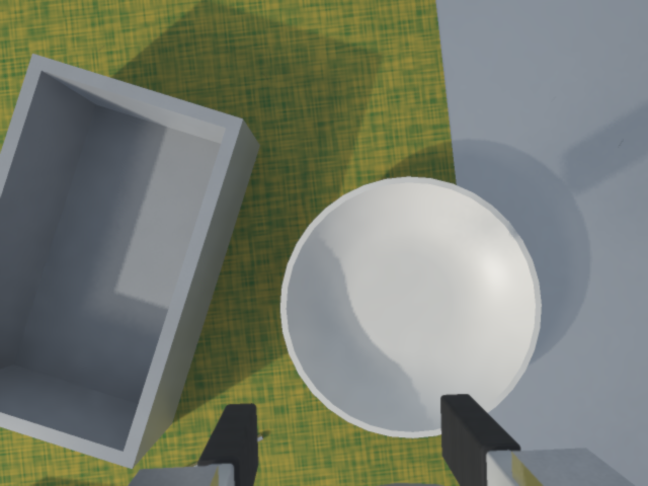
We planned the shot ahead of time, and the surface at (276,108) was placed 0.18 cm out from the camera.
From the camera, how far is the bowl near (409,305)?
24.2 cm.
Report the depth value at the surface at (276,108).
0.18 cm can't be right. It looks like about 24.8 cm.
